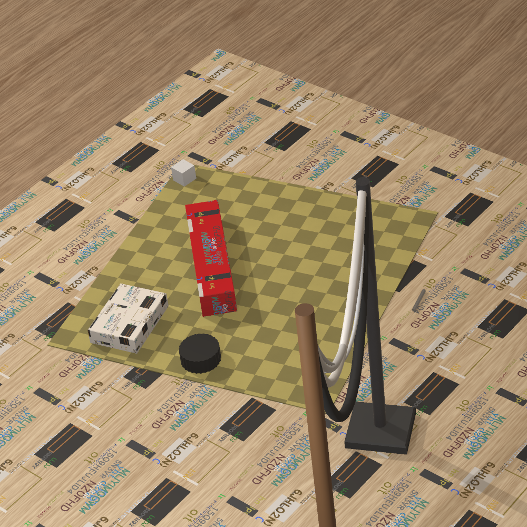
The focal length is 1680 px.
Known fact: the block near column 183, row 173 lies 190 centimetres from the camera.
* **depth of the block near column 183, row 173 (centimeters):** 190
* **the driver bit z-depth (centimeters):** 172
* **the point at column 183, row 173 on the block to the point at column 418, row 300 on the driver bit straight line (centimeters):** 34
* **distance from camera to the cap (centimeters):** 167
